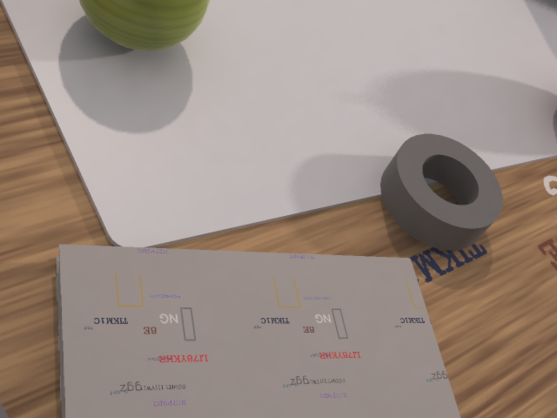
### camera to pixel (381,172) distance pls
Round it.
Somewhere near 0.41 m.

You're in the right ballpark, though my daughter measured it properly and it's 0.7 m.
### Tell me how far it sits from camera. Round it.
That's 0.7 m.

